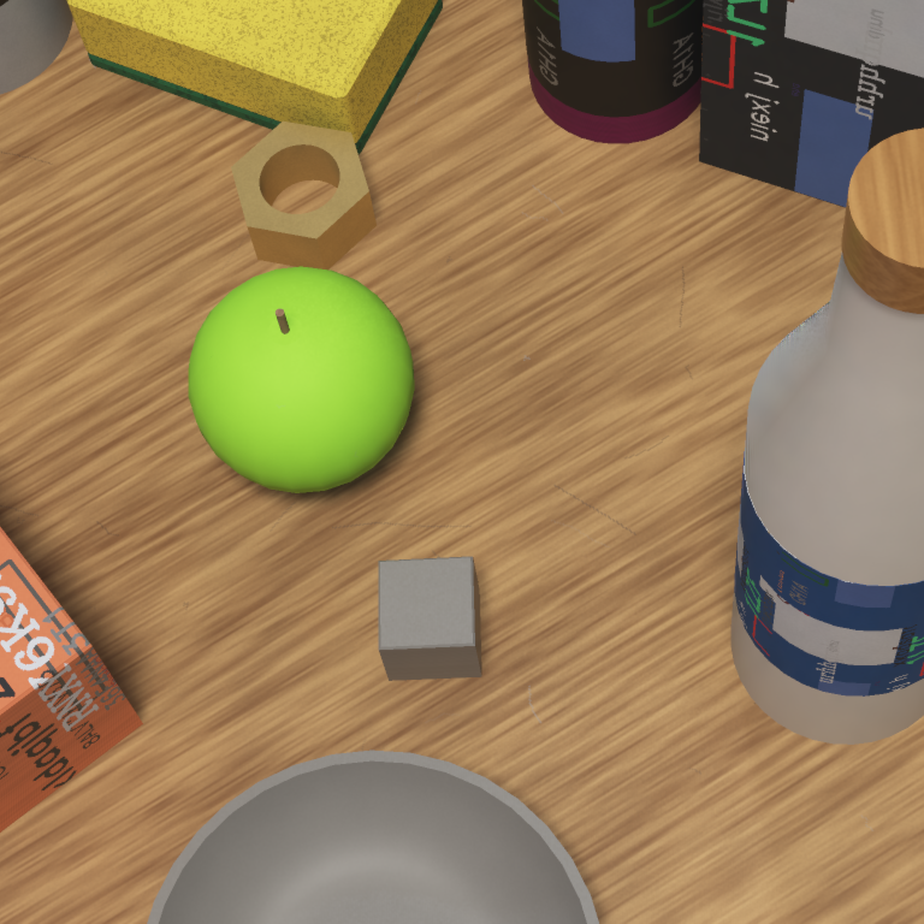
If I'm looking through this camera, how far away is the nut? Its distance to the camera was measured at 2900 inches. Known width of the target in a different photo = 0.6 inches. That 2900 inches doesn't fit this picture. I'd estimate 27.3 inches.
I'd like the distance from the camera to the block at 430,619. around 23.8 inches
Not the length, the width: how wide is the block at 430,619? around 1.1 inches
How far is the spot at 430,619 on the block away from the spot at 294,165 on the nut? around 6.5 inches
